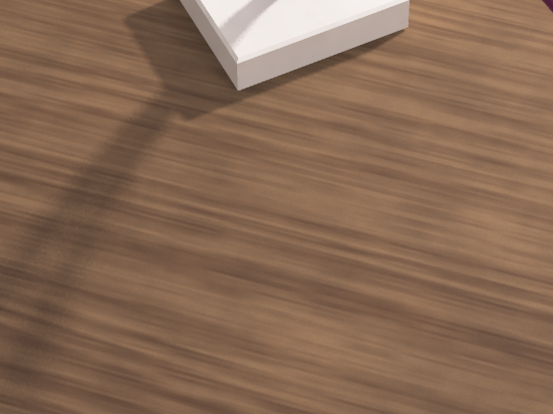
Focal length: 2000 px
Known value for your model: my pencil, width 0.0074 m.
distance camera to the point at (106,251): 1.08 m
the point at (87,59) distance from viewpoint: 1.17 m
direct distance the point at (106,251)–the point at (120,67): 0.13 m
